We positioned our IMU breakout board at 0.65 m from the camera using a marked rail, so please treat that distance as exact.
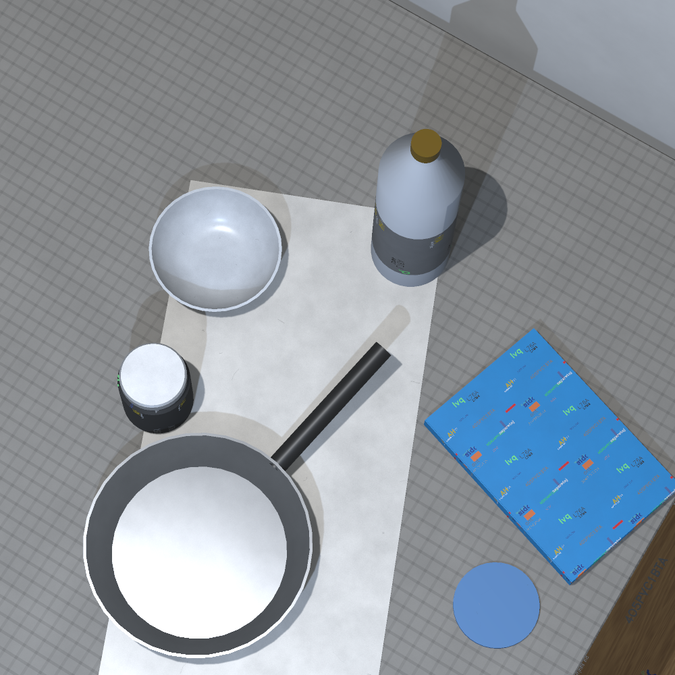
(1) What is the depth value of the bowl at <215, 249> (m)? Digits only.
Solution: 2.45
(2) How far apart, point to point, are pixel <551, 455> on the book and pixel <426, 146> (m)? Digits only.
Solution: 0.4
